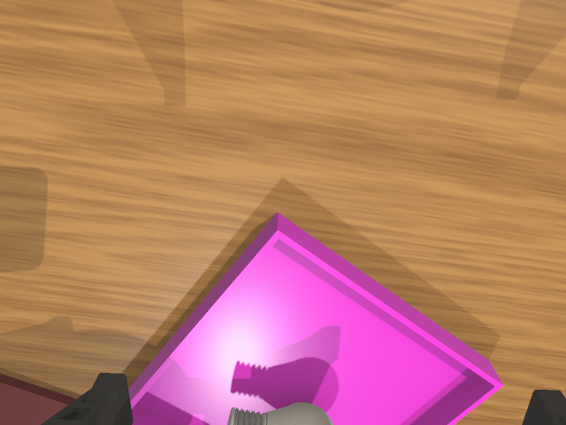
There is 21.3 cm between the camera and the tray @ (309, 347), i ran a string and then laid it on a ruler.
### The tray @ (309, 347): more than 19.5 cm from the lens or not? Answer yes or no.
yes

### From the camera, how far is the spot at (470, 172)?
approx. 18.2 cm

